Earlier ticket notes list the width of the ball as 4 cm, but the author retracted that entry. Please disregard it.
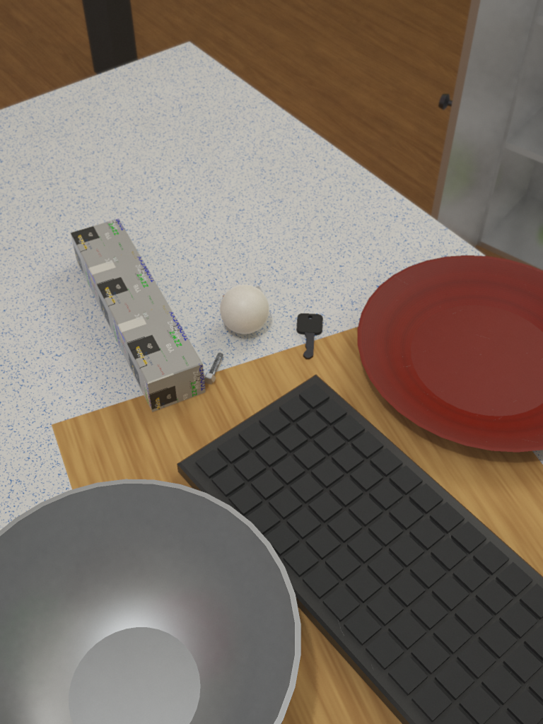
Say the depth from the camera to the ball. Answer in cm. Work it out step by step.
Real size ≈ 3.8 cm
Edge pixels: (227, 326), (261, 292)
Size in pixels = √((261 - 227)² + (326 - 292)²) = 48 px
Focal length ≈ 840 px
Depth = focal length · real size / size in pixels = 840 · 3.8 / 48 = 66.5 cm
